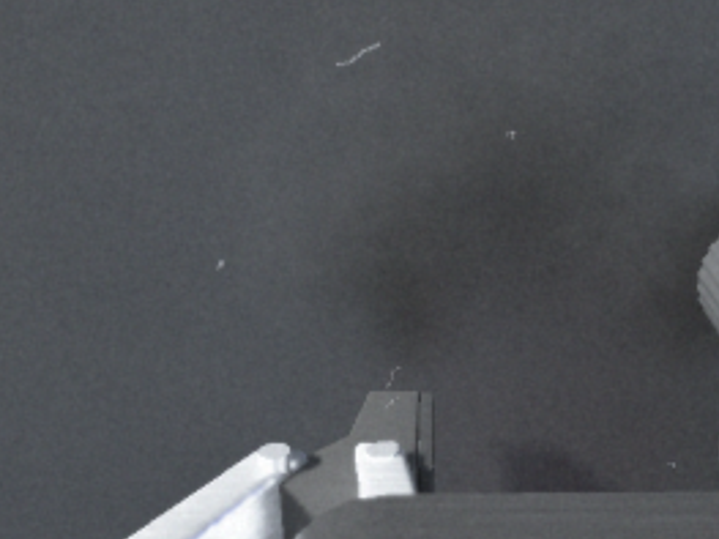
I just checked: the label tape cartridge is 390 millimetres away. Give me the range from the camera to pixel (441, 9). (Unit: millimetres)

Approximately 123 millimetres.

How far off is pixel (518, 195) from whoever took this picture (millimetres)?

I'd estimate 135 millimetres.

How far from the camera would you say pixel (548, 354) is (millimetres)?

148 millimetres, roughly.

